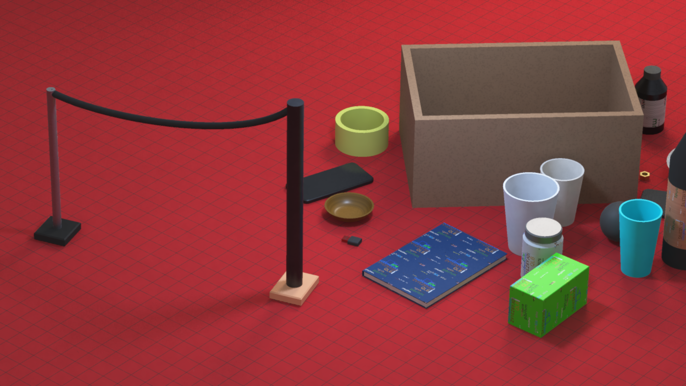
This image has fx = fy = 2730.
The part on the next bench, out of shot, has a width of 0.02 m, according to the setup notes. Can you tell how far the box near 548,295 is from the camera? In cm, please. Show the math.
Actual span ≈ 9.4 cm
Opposite edges: (530, 271), (566, 318)
Span in the image = √((566 − 530)² + (318 − 271)²) = 59 px
Distance = focal length × actual span ÷ span in the image = 2730 × 9.4 ÷ 59 = 434.9 cm
